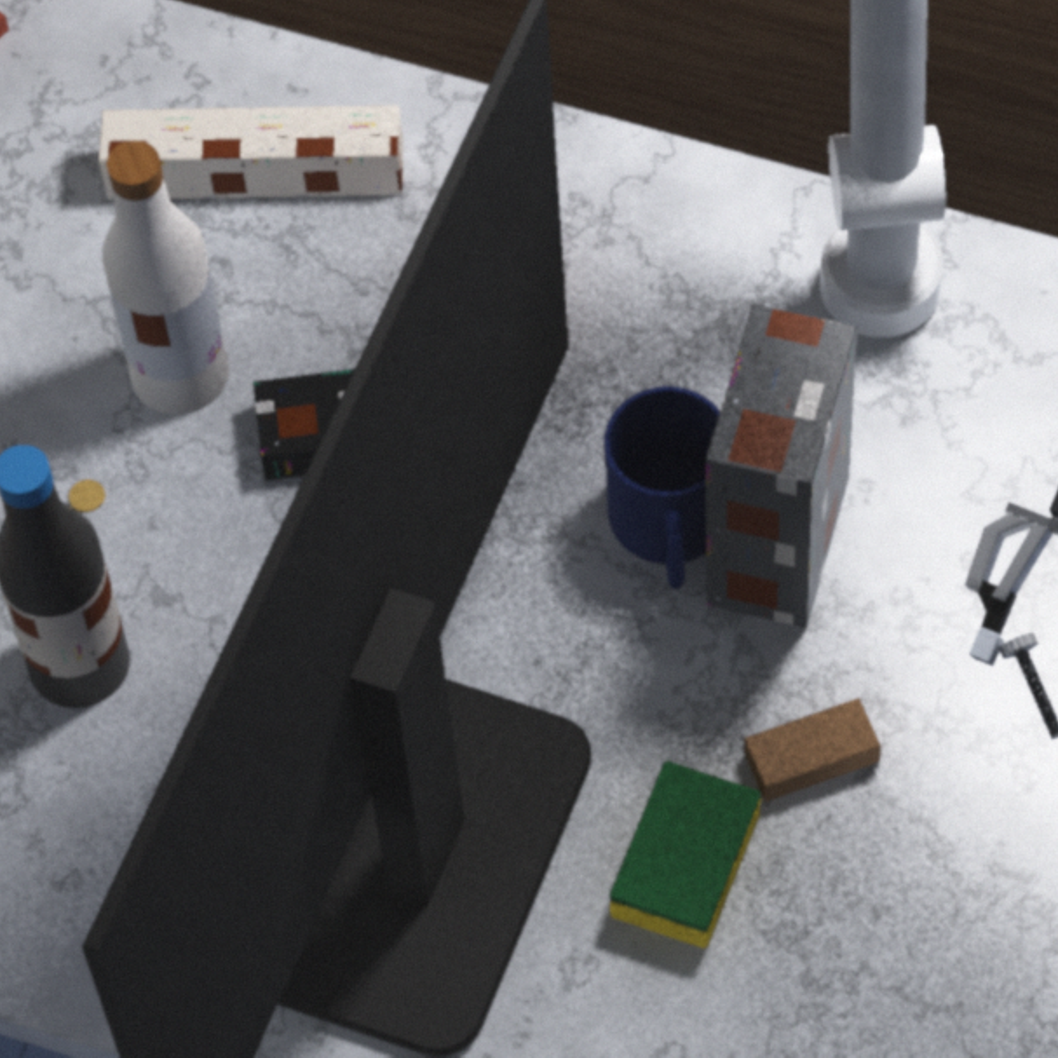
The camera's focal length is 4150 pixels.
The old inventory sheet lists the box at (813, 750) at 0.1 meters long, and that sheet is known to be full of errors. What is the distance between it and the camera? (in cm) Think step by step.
Physical size: about 7.4 cm
Edges: (752, 770), (872, 728)
Apparent size = sqrt((872 - 752)^2 + (770 - 728)^2) = 127 px
Distance = focal length * physical size / apparent size = 4150 * 7.4 / 127 = 241.8 cm
